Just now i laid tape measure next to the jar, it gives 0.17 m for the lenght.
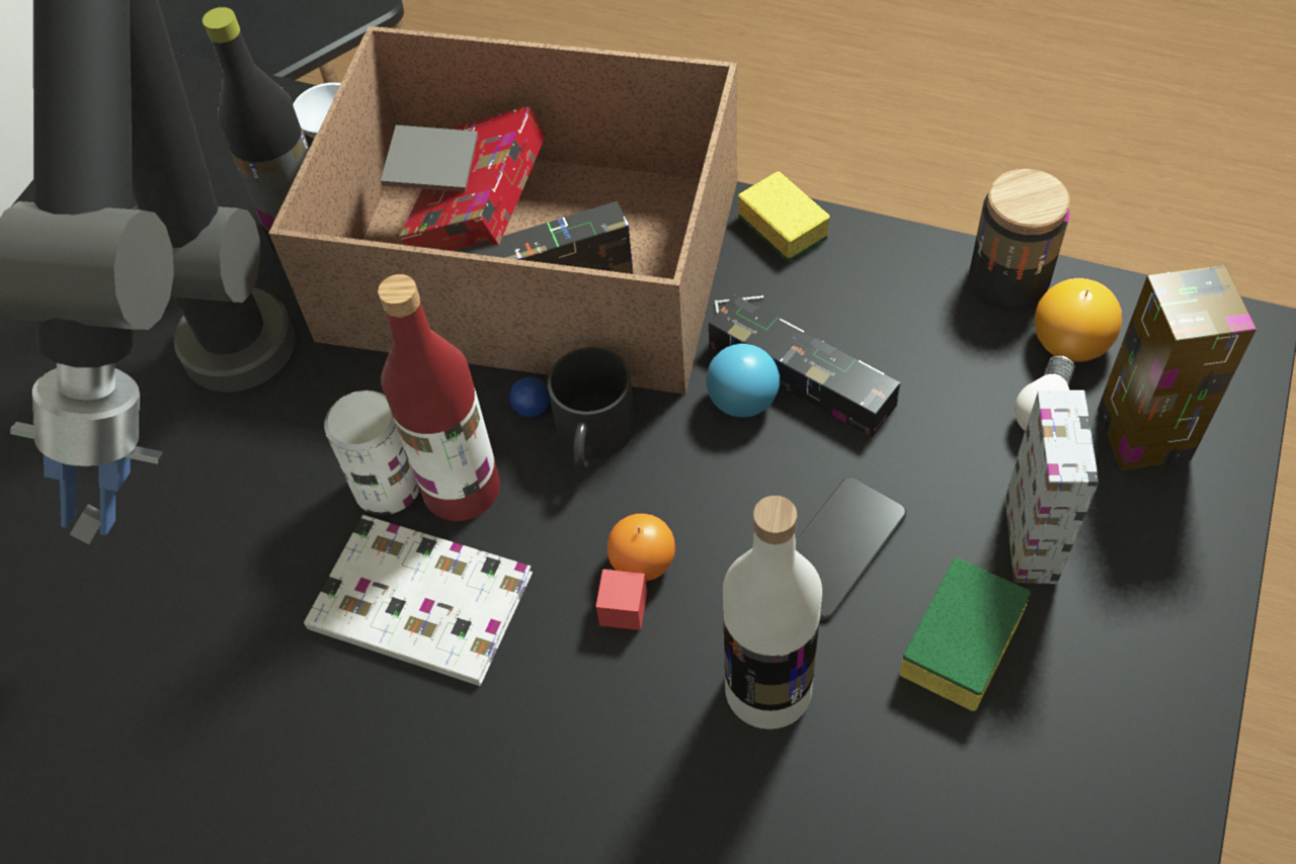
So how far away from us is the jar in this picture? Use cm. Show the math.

Real size ≈ 17.0 cm (your figure)
Edge pixels: (999, 304), (1037, 170)
Apparent size = √((1037 − 999)² + (304 − 170)²) = 139 px
Focal length ≈ 1380 px
Distance = focal length × real size ÷ apparent size = 1380 × 17.0 ÷ 139 = 168.8 cm
